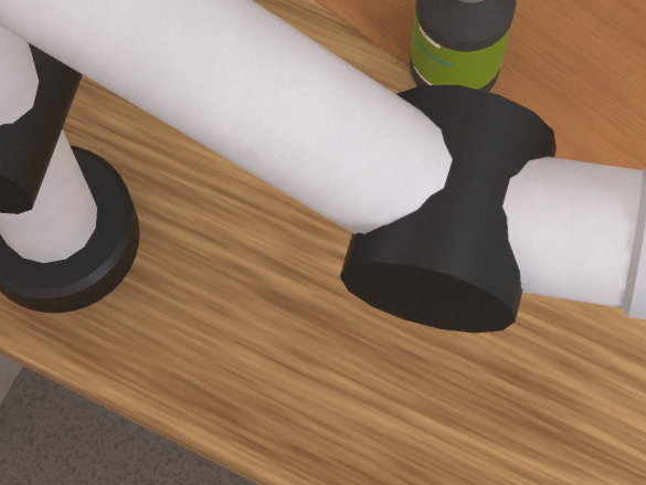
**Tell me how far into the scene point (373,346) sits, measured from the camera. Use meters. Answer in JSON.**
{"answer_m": 0.735}

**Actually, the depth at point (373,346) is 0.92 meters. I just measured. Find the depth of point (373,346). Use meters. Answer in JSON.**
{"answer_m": 0.92}

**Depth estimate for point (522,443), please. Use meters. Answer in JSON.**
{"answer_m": 0.896}

